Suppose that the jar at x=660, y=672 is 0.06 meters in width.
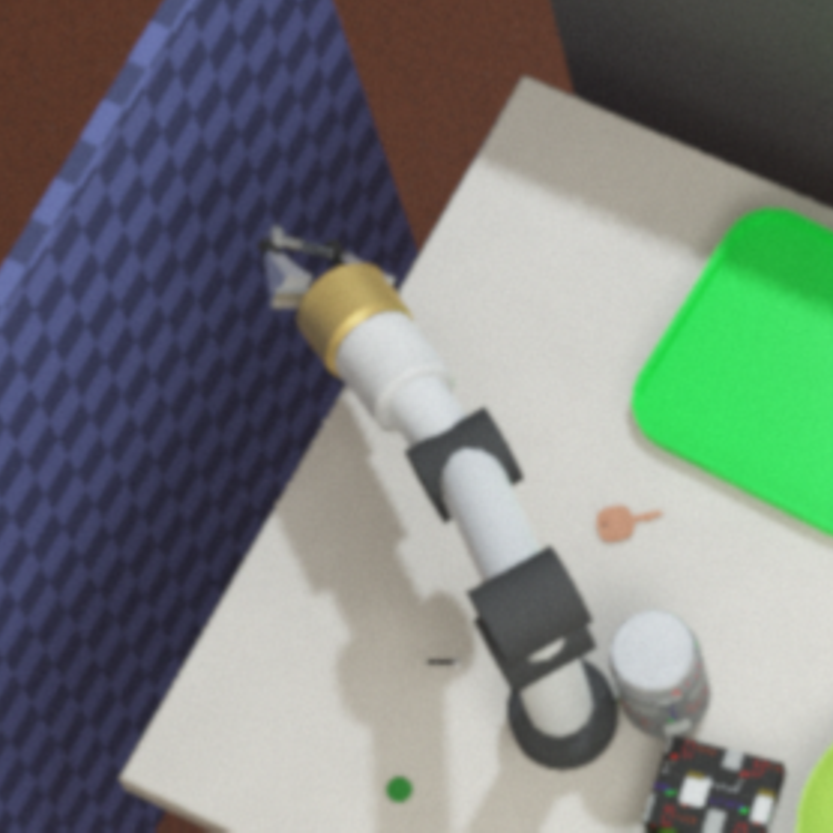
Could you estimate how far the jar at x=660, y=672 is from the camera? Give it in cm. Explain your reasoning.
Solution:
Actual size ≈ 6.0 cm (your figure)
Opposite edges: (618, 685), (702, 661)
Size in the image = √((702 − 618)² + (685 − 661)²) = 87 px
Focal length ≈ 5130 px
Distance from the camera = focal length × actual size ÷ size in the image = 5130 × 6.0 ÷ 87 = 353.8 cm
